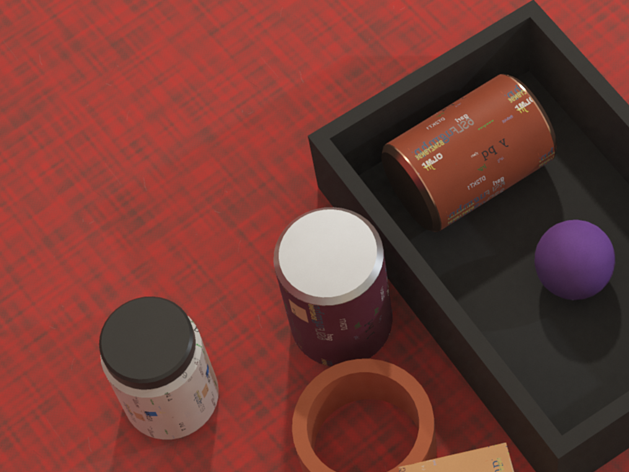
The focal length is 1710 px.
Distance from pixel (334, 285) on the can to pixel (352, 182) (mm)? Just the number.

104

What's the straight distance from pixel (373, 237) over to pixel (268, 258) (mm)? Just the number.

146

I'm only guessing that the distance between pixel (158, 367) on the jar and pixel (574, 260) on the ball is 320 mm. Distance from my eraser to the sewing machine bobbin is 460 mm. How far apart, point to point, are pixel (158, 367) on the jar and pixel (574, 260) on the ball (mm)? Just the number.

296

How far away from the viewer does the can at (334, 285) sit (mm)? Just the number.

1134

